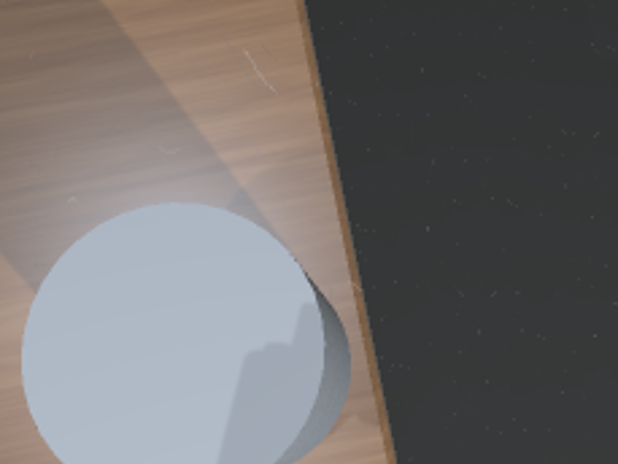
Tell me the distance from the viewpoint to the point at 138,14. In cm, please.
~30.2 cm
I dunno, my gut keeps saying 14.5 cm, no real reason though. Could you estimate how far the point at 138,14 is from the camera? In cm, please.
~30.2 cm
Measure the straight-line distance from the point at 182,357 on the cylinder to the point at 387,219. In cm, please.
~97.8 cm
